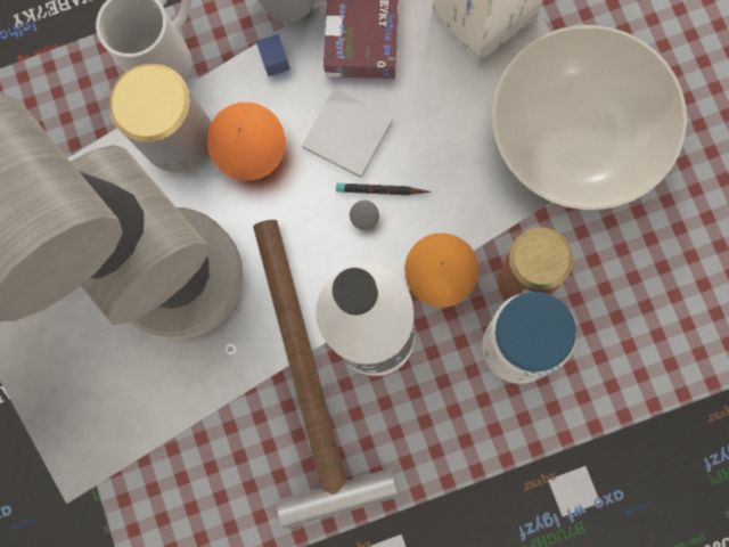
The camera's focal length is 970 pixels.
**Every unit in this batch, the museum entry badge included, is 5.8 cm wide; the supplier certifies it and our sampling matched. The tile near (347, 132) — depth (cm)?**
Roughly 96.2 cm.

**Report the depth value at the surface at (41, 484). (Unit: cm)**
Roughly 165.1 cm.

